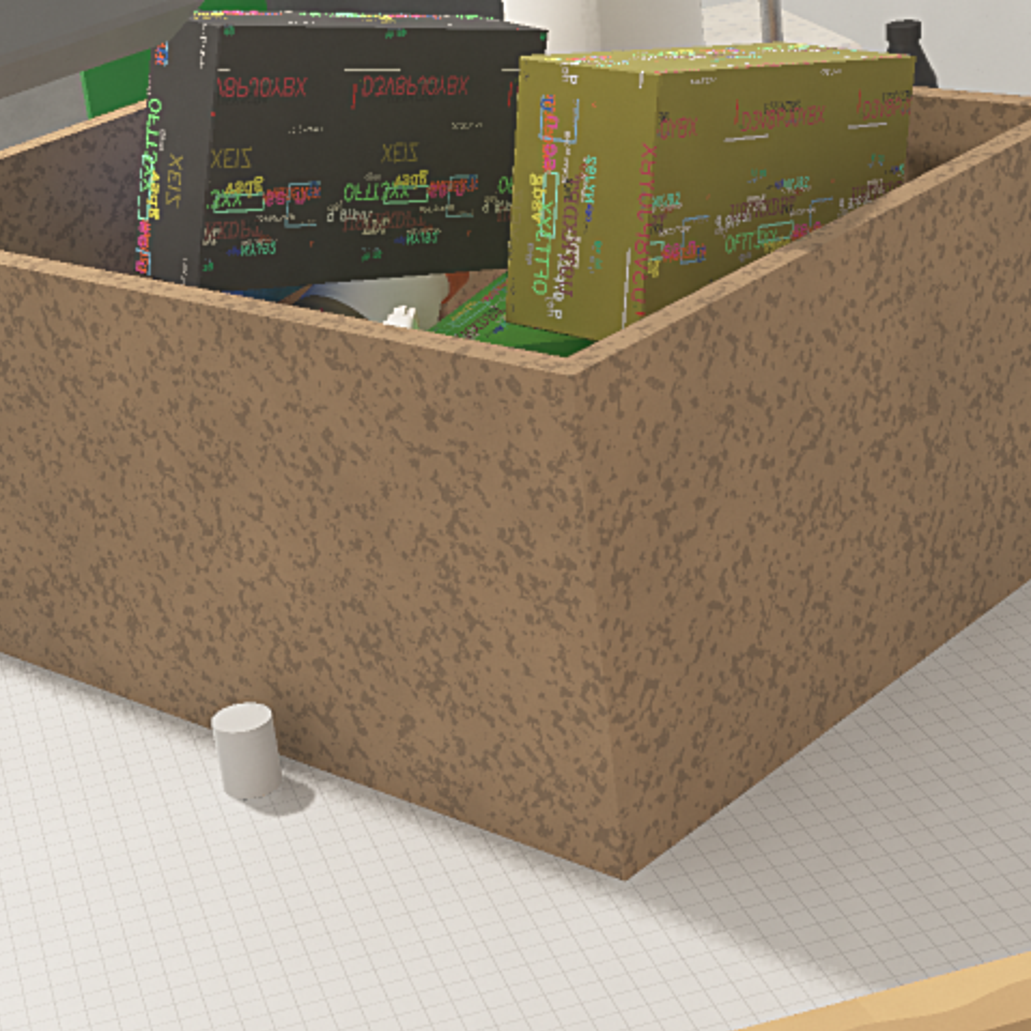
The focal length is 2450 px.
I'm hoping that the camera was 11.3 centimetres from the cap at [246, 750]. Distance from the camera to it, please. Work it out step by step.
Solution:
Physical span ≈ 2.0 cm
Endpoints: (219, 755), (276, 746)
Apparent span = √((276 − 219)² + (755 − 746)²) = 58 px
Depth = focal length × physical span ÷ apparent span = 2450 × 2.0 ÷ 58 = 84.5 cm
